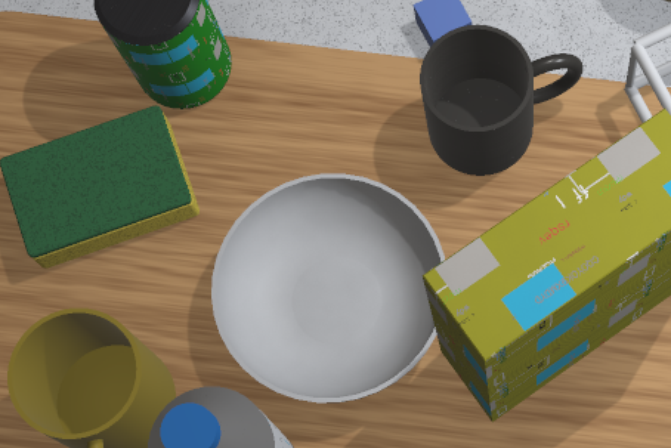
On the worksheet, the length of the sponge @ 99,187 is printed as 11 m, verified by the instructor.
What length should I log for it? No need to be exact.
I think there's been a mix-up: it looks like 11 cm, not 11 m.
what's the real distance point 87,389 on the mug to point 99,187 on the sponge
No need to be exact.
around 13 cm
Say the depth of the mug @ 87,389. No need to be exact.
around 107 cm
